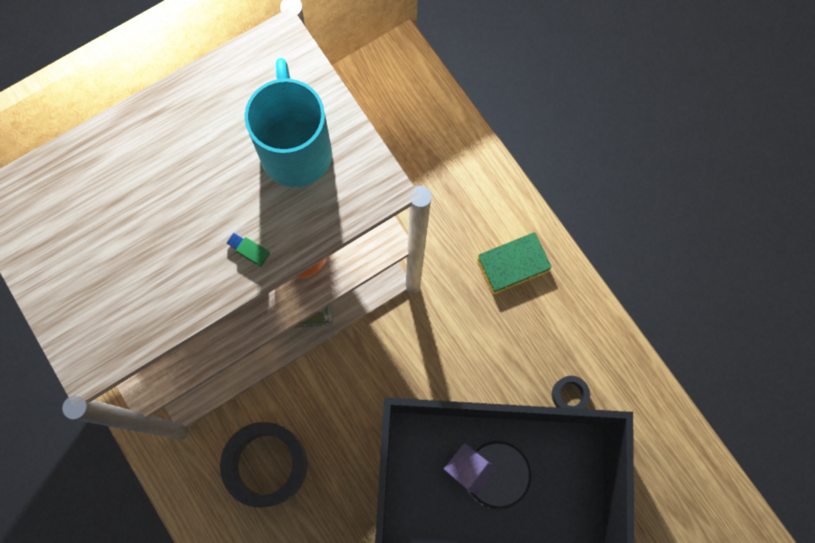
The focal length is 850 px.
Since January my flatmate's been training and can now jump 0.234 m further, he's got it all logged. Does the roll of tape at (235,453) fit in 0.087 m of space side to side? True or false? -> False
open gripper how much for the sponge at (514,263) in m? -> 0.058
